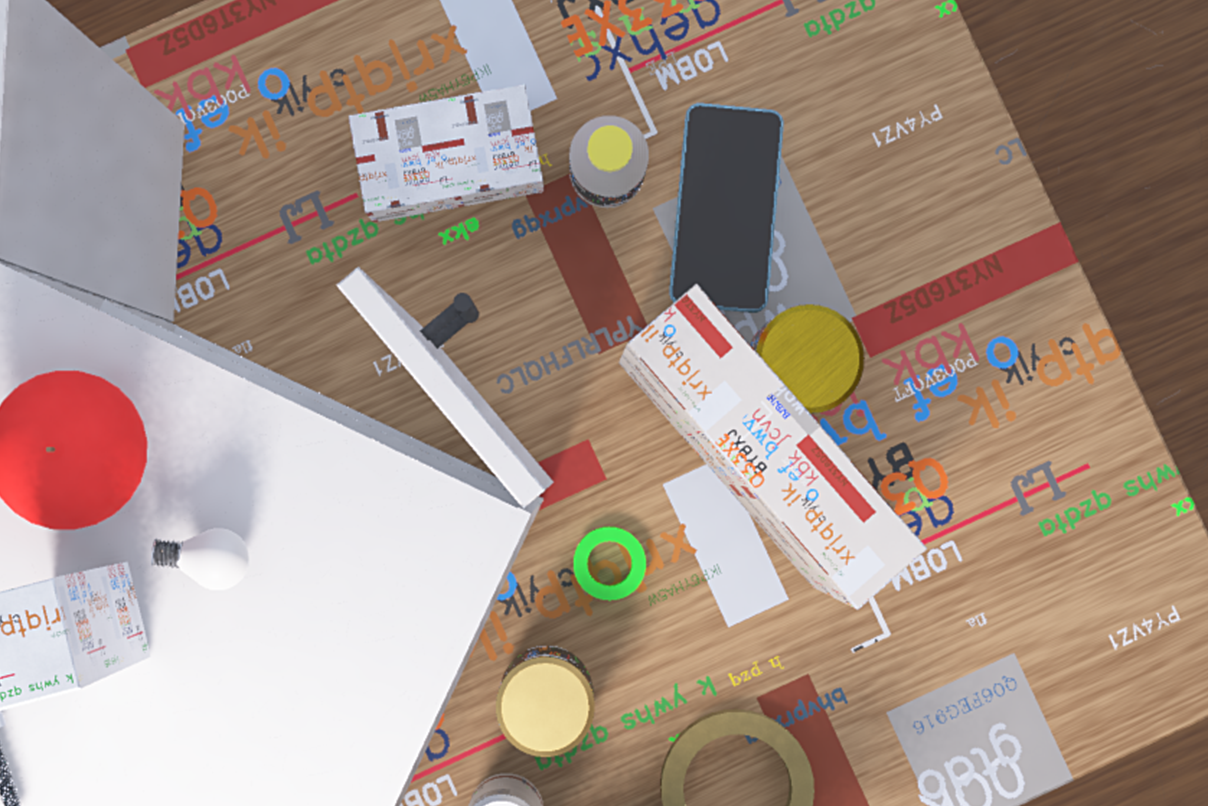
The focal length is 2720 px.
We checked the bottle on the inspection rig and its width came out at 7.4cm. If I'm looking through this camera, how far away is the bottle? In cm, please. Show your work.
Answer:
Actual size ≈ 7.4 cm, as given
Edge pixels: (570, 161), (647, 161)
Size in pixels = 647 − 570 = 77 px
Distance = focal length × actual size / size in pixels = 2720 × 7.4 / 77 = 261.4 cm
